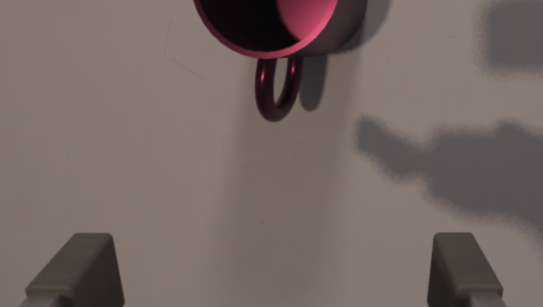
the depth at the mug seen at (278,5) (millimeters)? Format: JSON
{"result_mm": 316}

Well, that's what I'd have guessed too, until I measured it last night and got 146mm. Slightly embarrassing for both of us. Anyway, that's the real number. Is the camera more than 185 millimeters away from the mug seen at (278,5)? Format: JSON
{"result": false}

